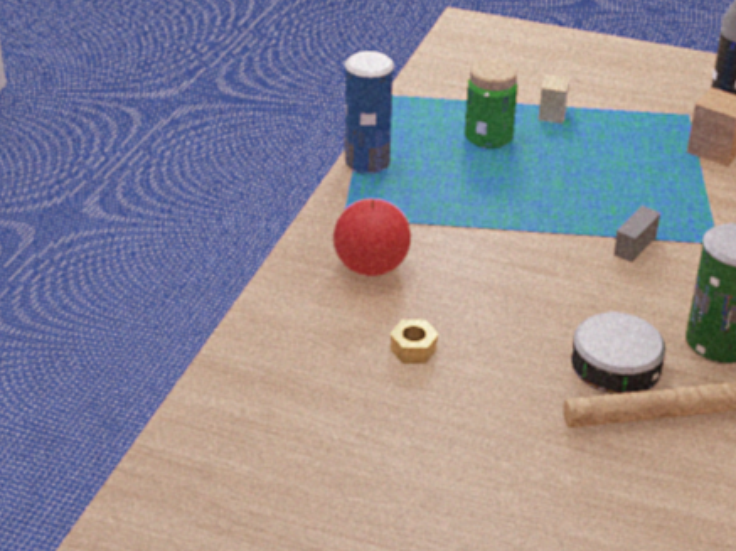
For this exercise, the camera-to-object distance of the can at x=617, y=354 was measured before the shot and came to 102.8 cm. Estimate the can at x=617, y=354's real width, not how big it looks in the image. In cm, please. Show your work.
Distance from the camera = 102.8 cm (as stated)
Edge pixels: (571, 353), (664, 353)
Span in pixels = 664 - 571 = 93 px
Focal length ≈ 1280 px
True span = distance from the camera · span in pixels / focal length = 102.8 · 93 / 1280 = 7.5 cm
